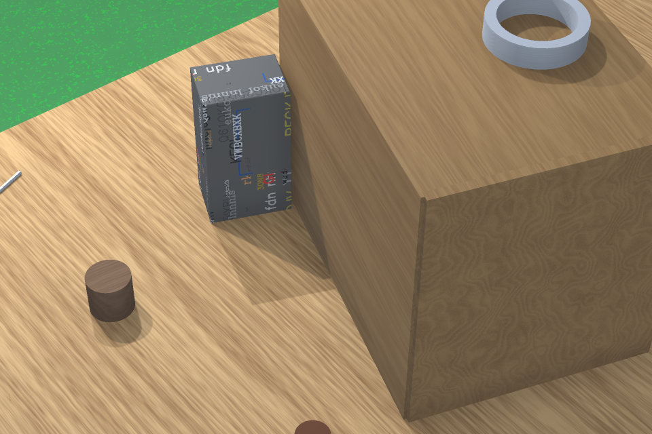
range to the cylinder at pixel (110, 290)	1.362 meters
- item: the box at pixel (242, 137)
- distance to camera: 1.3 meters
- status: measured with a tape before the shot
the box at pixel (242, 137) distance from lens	1.3 meters
